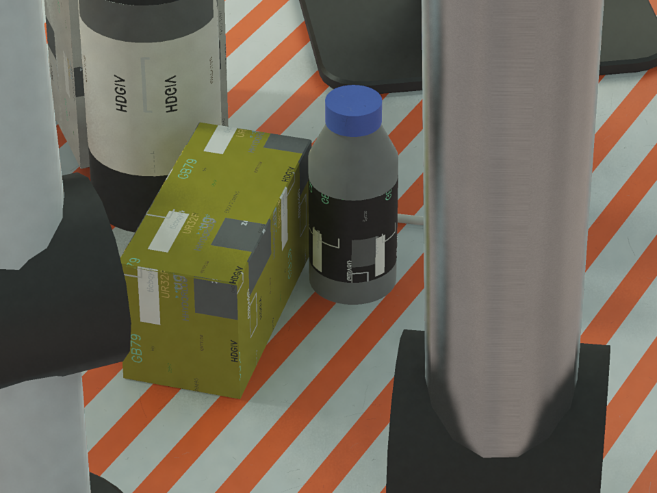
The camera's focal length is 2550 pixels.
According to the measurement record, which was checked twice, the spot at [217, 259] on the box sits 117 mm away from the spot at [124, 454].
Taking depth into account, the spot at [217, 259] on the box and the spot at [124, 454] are 117 mm apart.
